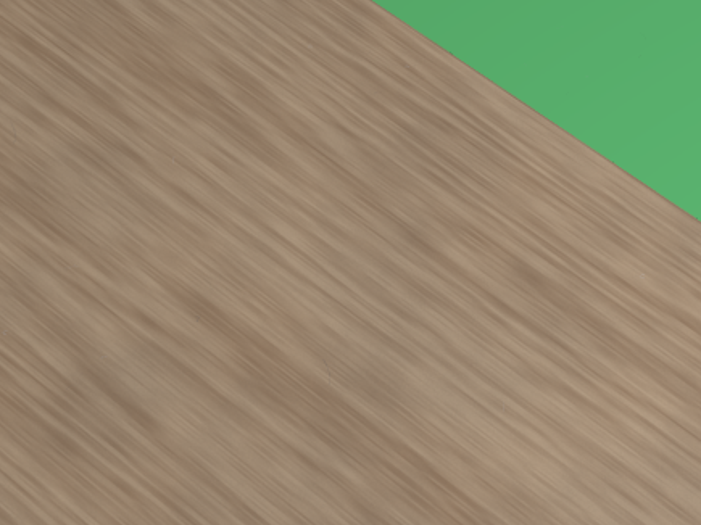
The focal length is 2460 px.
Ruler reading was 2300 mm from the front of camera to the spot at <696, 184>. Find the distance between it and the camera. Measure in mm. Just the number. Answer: 2300
